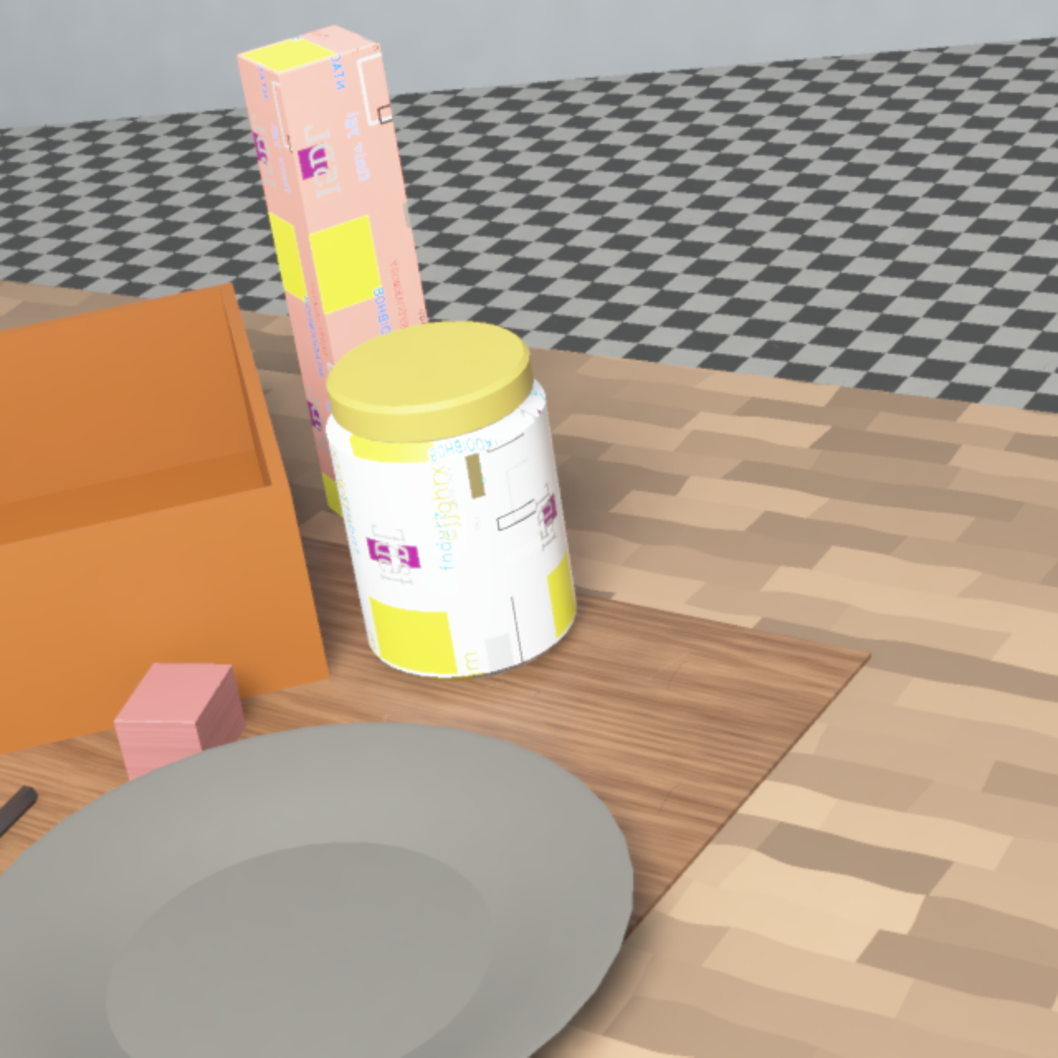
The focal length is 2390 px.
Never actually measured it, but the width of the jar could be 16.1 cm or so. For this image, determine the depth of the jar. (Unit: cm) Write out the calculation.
Actual size ≈ 7.9 cm
Edges: (344, 519), (558, 483)
Apparent size = √((558 − 344)² + (519 − 483)²) = 217 px
Distance = focal length × actual size / apparent size = 2390 × 7.9 / 217 = 87.0 cm
